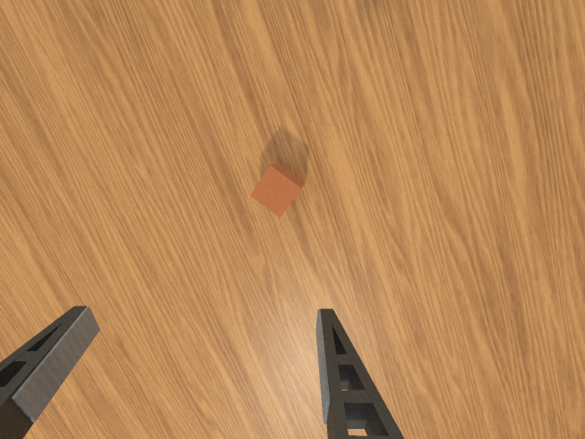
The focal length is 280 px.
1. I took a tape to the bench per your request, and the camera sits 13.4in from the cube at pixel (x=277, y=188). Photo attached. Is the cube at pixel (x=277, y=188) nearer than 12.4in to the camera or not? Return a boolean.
False
